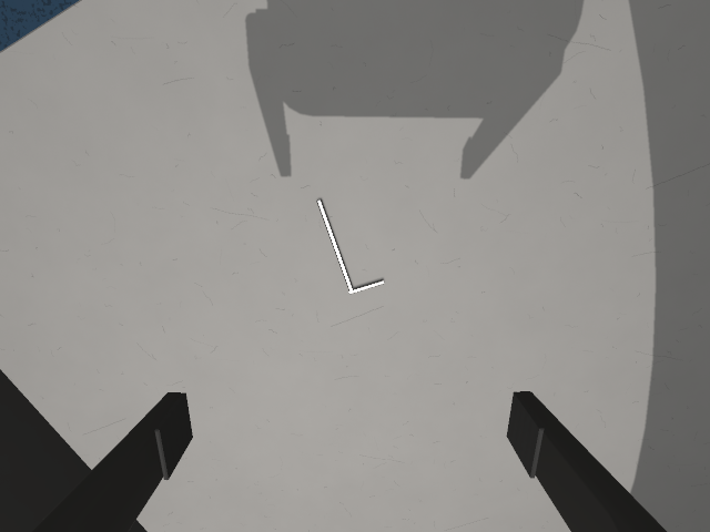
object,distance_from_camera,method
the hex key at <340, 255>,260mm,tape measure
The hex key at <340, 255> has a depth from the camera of 260mm.
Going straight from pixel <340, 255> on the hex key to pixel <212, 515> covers 299mm.
